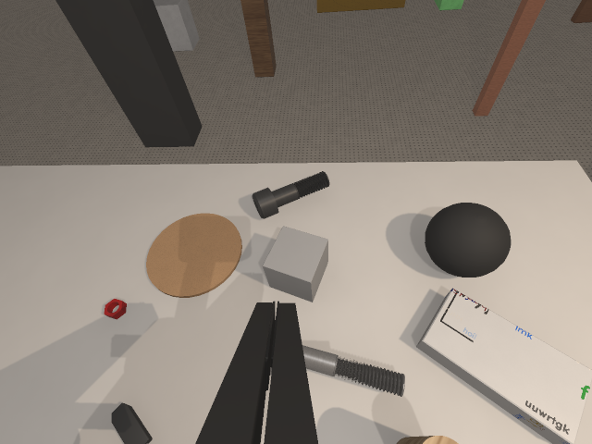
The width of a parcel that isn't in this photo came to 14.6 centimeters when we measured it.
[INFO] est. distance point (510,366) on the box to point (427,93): 207.6 centimeters
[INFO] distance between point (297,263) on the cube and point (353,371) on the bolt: 9.2 centimeters
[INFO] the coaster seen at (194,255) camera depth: 31.6 centimeters
